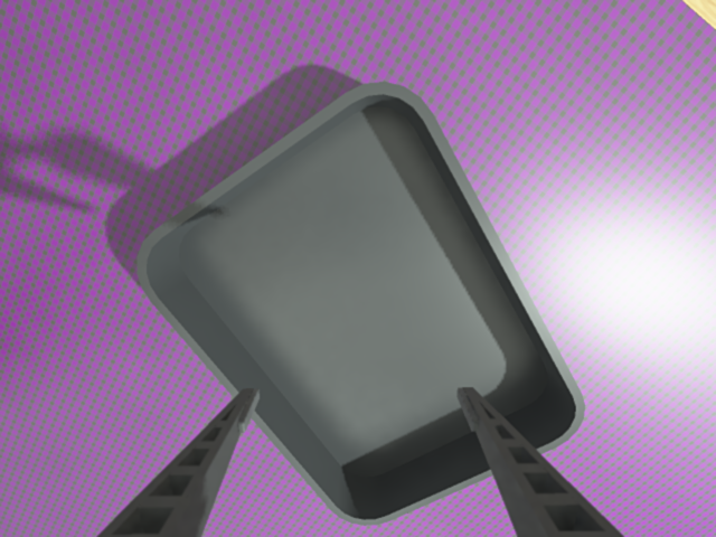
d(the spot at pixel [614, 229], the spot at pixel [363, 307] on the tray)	20.9cm
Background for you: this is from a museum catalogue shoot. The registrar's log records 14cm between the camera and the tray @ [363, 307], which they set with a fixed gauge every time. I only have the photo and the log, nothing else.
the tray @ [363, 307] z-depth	14cm
